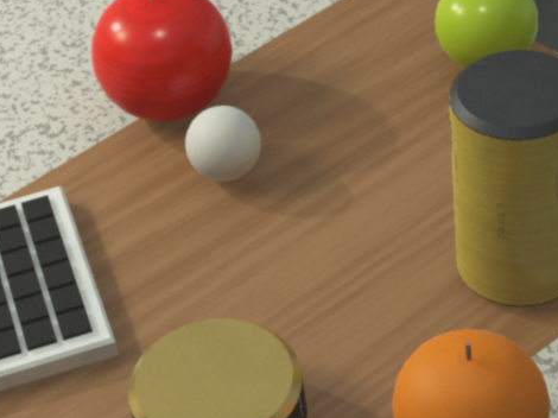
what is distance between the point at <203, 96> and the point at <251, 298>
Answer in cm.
approximately 14.4 centimetres
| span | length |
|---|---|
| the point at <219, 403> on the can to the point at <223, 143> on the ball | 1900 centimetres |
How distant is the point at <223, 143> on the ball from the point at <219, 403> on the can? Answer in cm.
That 1900 centimetres doesn't fit this picture. I'd estimate 18.8 centimetres.
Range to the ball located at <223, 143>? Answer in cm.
approximately 95.5 centimetres
